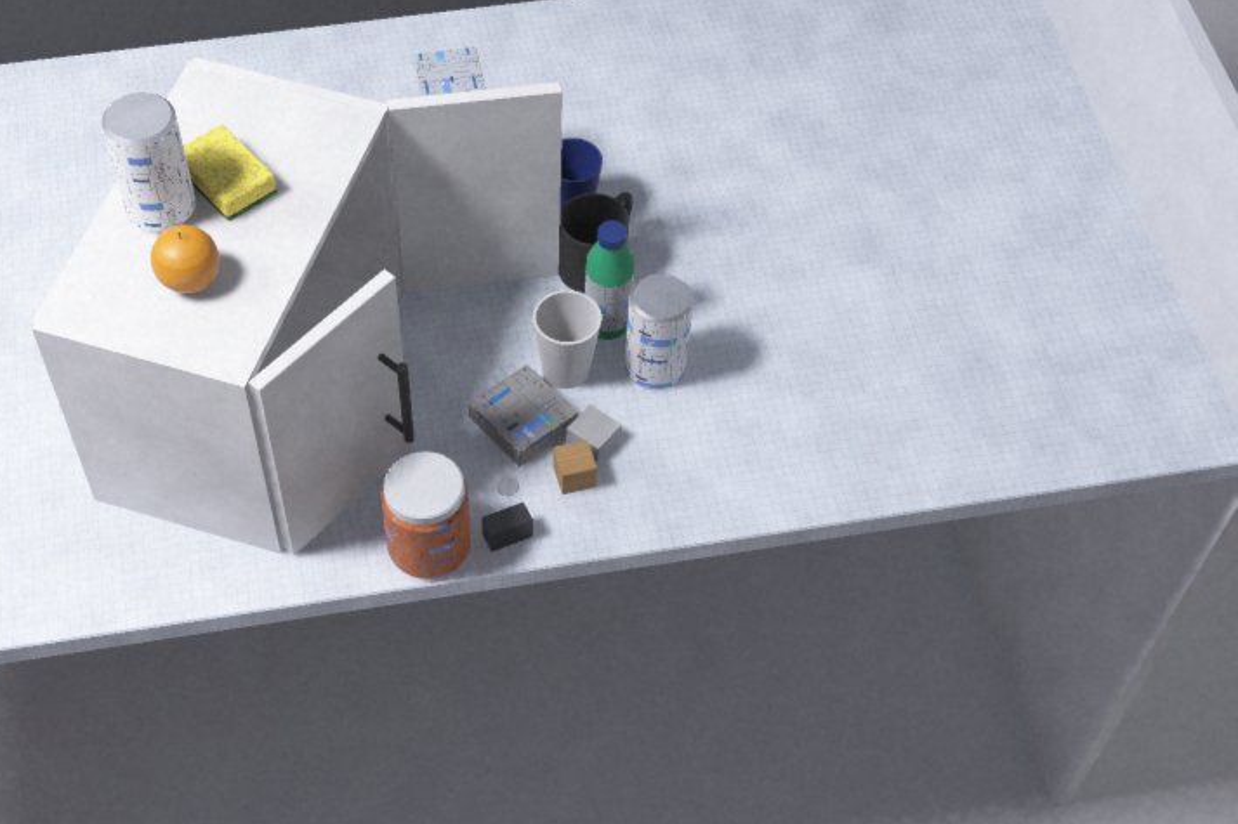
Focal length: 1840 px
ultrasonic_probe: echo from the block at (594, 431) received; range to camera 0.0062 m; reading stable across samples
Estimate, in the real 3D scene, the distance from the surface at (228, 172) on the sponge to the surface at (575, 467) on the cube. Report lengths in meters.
Roughly 0.46 m.
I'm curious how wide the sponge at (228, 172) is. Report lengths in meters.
Roughly 0.06 m.
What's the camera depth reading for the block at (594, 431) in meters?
That 0.0062 m doesn't fit this picture. I'd estimate 1.93 m.
